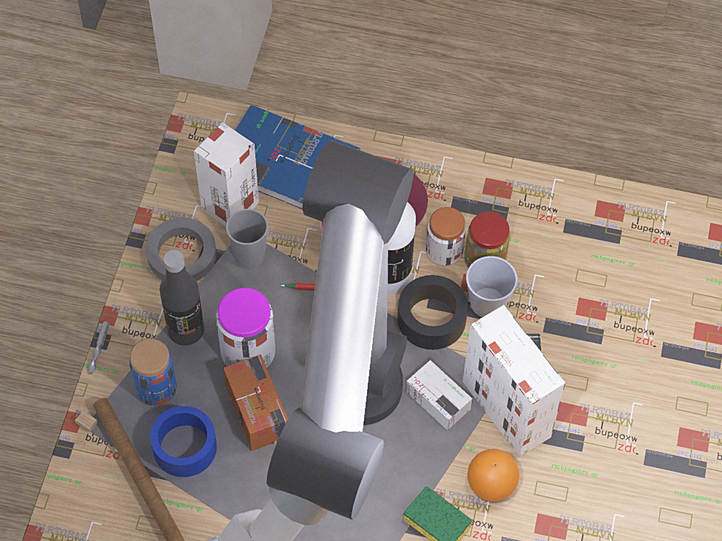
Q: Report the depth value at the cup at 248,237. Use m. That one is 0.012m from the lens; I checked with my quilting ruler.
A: 0.012m can't be right. It looks like about 2.83m.
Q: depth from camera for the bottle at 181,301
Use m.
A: About 2.63m.
